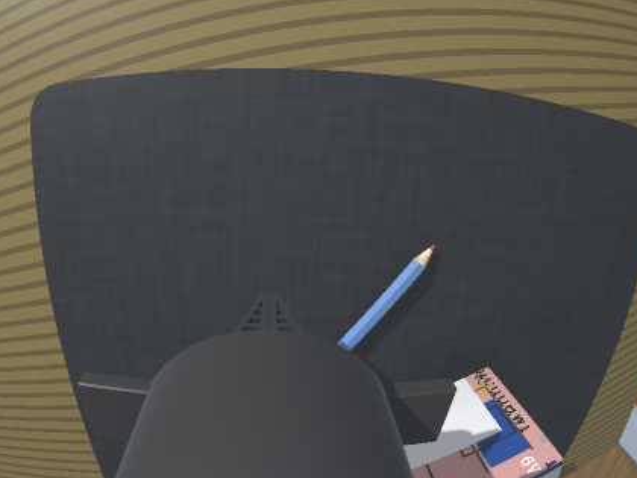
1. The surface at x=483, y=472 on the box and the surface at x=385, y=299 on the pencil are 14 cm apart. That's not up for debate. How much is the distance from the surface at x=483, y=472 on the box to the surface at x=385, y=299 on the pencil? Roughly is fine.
Using the given value, 14 cm.
